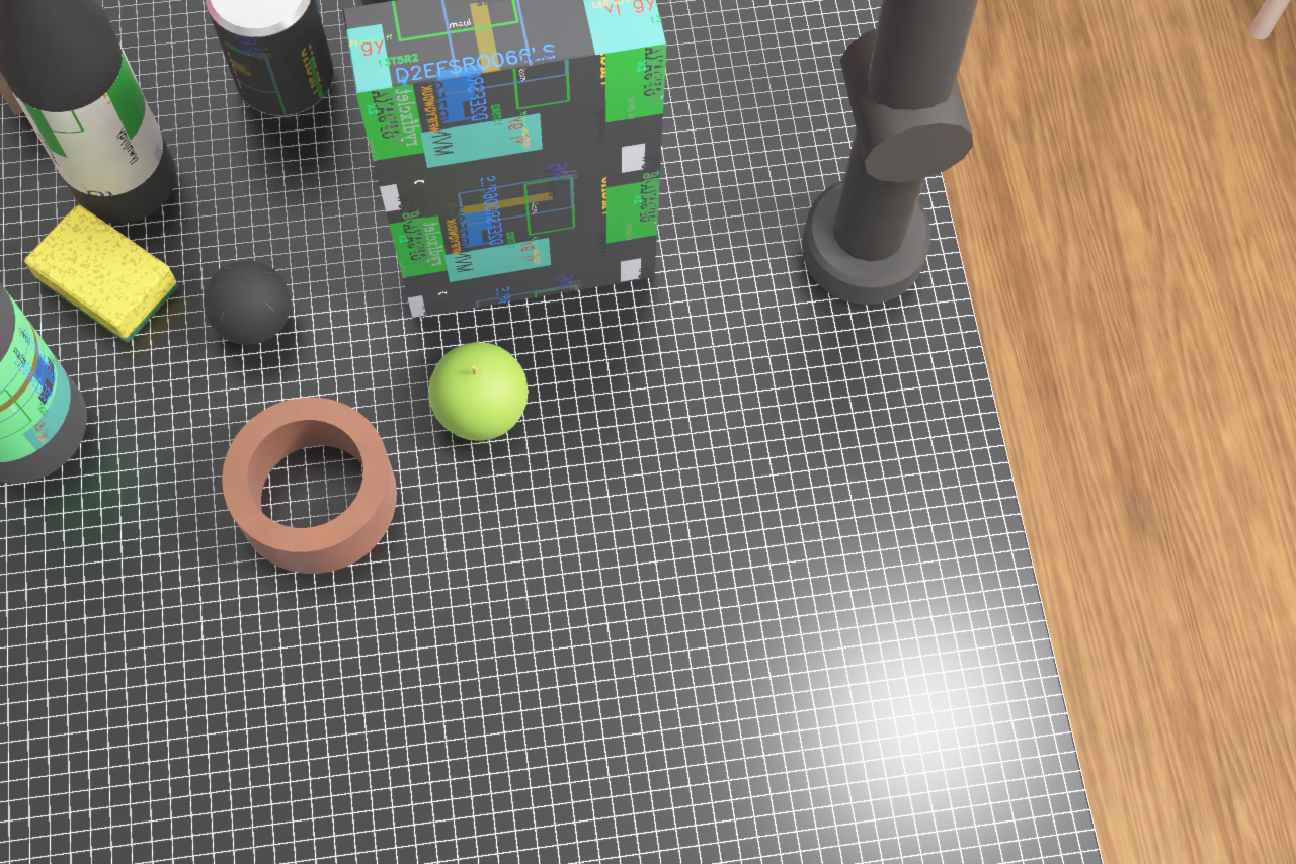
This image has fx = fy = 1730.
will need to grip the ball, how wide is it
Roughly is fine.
About 2 inches across.
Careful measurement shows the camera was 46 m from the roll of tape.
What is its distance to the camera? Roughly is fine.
Roughly 46 inches. The 46 m figure must have the wrong number or unit.
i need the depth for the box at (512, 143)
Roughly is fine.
It's 41 inches away.
